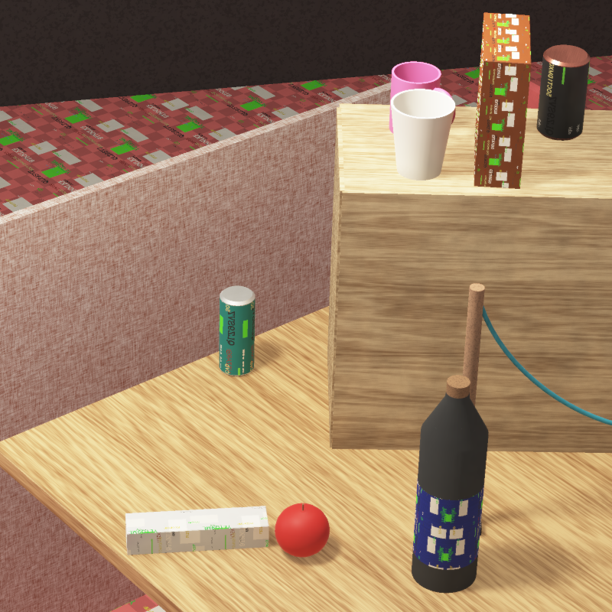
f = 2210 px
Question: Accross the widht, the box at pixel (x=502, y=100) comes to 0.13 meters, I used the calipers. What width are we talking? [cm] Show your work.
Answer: Real size = 13.0 cm (given)
Answer: 13.0 cm
